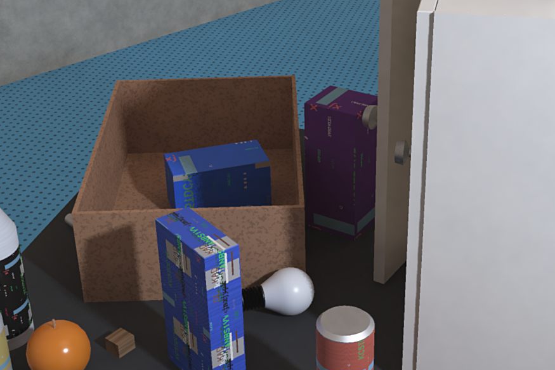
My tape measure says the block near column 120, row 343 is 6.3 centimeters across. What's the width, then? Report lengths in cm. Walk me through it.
Actual size = 6.3 cm (given)
No estimate is needed, so the answer is 6.3 cm.
